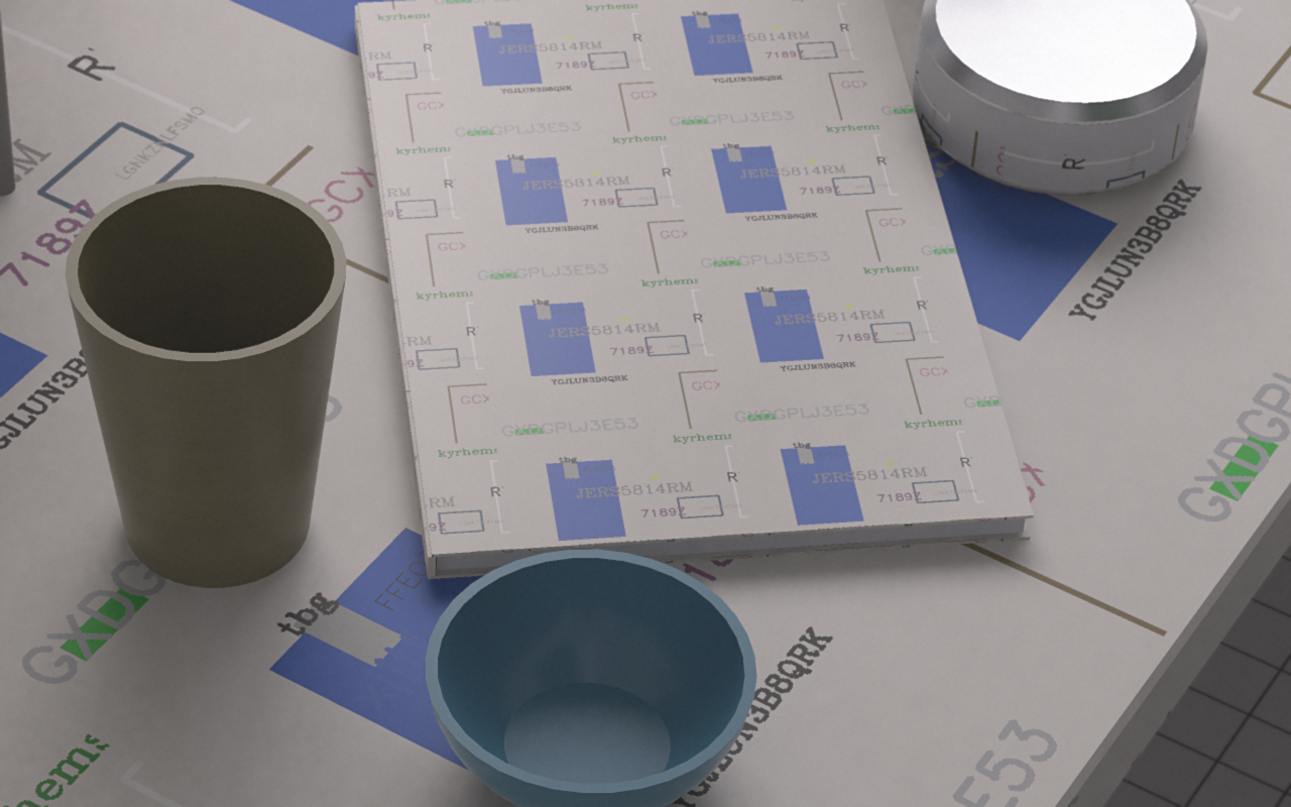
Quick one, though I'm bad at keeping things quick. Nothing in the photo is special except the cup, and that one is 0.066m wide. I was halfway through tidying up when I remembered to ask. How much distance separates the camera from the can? About 1.2m.
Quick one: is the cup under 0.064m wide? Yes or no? No.
